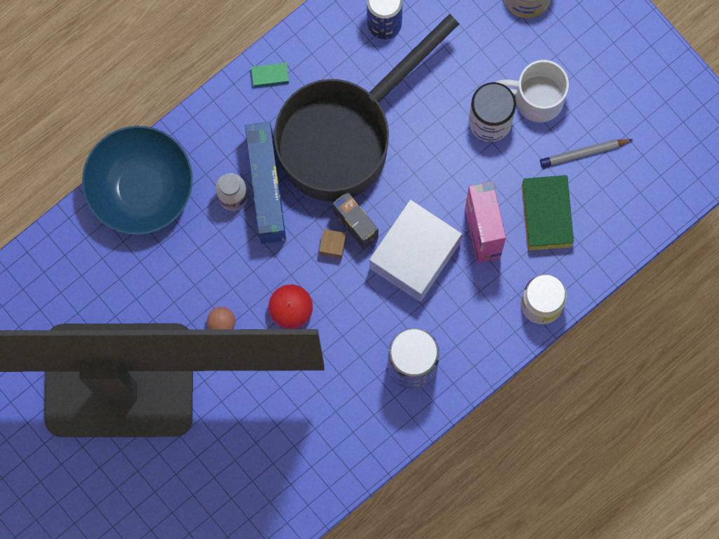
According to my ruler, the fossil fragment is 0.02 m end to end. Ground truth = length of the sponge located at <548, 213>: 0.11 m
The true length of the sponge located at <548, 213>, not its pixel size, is 0.11 m.
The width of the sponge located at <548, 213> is 0.07 m.
